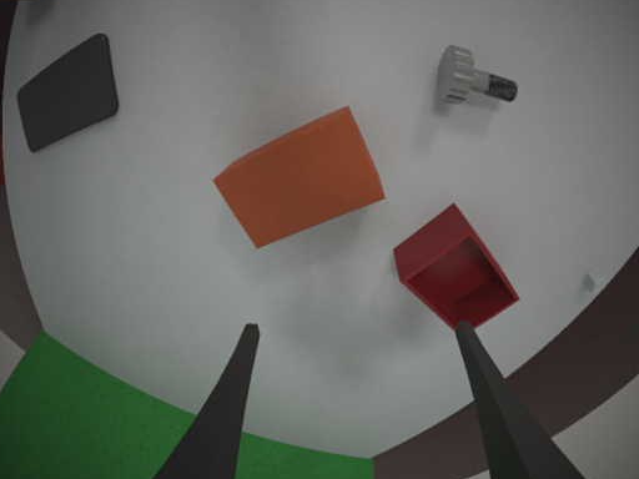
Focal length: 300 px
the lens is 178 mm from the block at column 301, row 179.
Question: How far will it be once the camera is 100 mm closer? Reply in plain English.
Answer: That comes to 78 mm.

